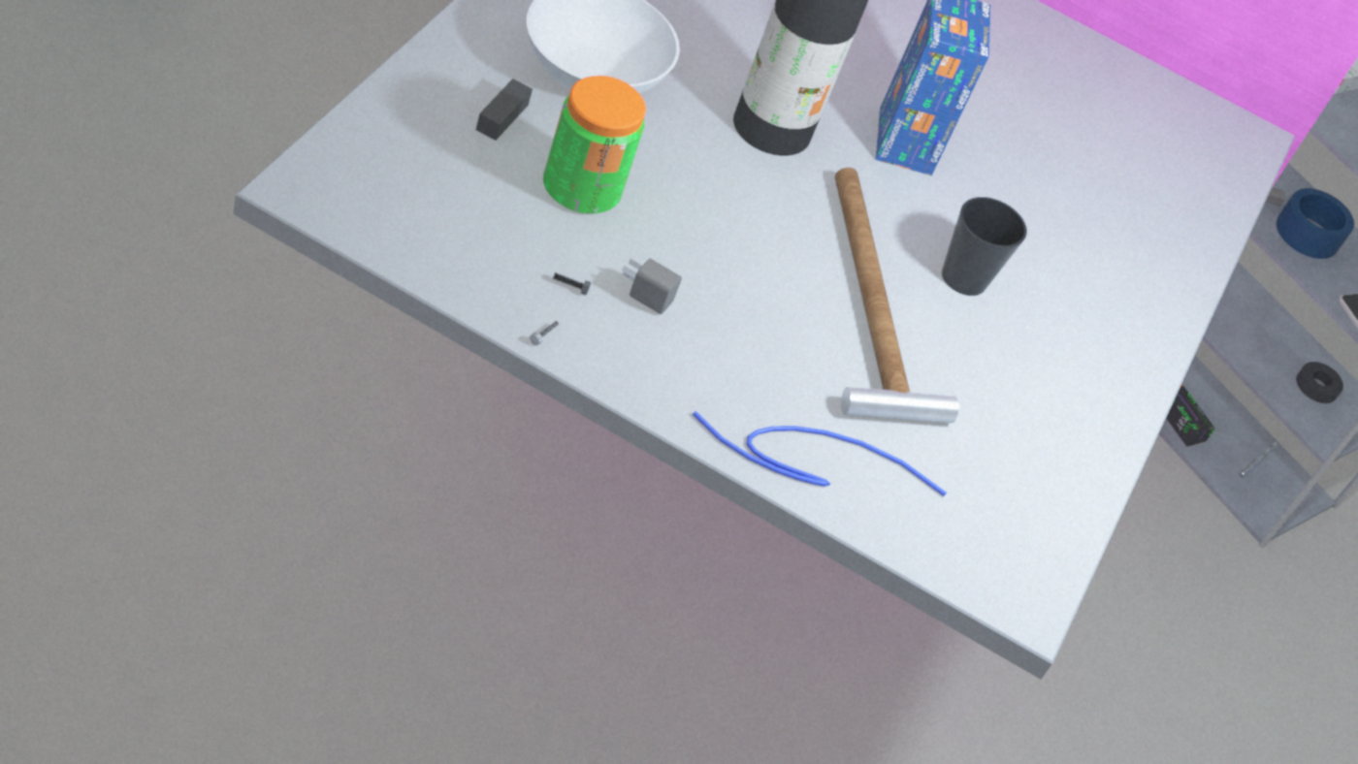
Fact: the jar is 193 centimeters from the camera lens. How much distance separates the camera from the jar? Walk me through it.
Depth ~ 193.0 cm (given)
There's nothing to calculate: the depth is 193.0 cm.
